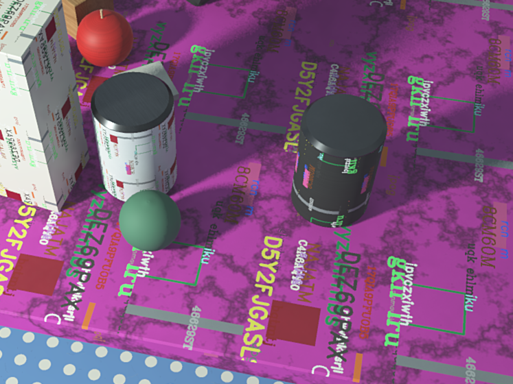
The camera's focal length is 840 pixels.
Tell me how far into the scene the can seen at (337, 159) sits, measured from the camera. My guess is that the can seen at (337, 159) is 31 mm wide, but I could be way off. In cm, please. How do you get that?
Real size ≈ 7.2 cm
Edge pixels: (297, 150), (377, 170)
Apparent size = √((377 - 297)² + (170 - 150)²) = 82 px
Depth = focal length · real size / apparent size = 840 · 7.2 / 82 = 73.8 cm
